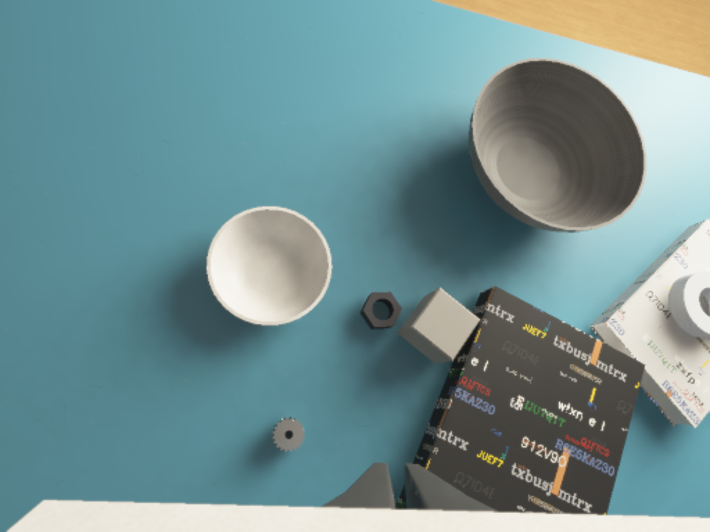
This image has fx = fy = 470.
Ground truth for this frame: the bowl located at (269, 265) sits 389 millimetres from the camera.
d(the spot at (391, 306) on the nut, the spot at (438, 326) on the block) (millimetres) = 46
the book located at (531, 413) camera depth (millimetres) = 371
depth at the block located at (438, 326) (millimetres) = 363
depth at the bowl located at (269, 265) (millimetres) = 389
